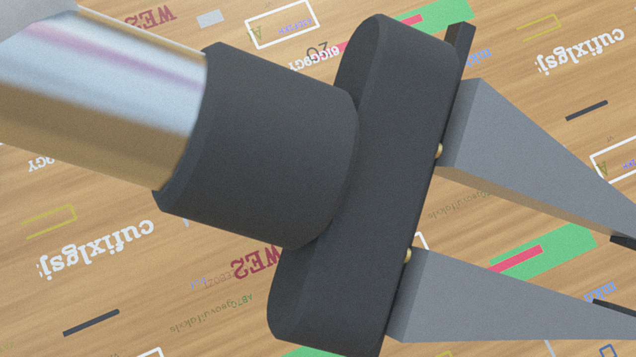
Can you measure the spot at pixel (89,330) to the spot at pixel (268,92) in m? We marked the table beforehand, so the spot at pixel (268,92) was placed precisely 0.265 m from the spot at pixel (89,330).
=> 0.265 m
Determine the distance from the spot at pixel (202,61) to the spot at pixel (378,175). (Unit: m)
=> It comes to 0.045 m.
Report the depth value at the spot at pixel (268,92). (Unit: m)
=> Depth: 0.158 m.
